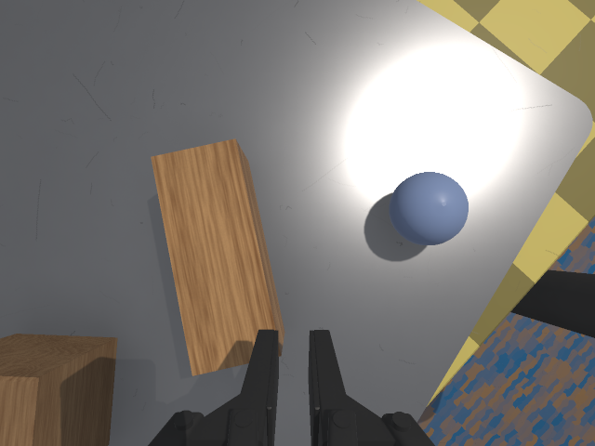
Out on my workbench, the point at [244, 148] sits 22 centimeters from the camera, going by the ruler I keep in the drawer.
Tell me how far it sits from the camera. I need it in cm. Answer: 22
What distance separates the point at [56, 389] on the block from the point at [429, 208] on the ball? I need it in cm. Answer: 21.2
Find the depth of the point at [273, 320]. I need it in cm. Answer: 16.6
